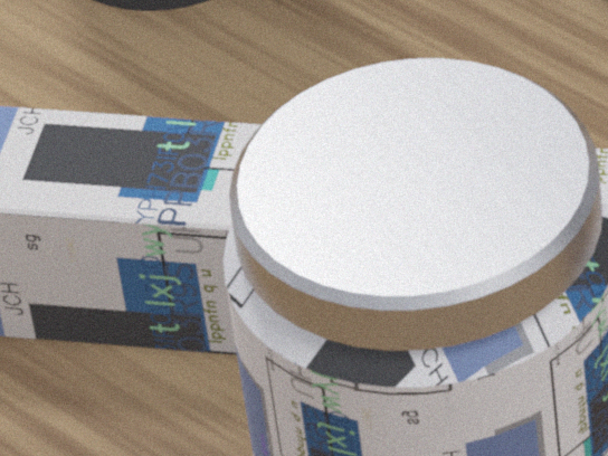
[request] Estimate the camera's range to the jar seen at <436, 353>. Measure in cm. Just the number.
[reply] 85.7
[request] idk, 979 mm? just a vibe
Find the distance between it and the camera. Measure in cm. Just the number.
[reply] 85.7
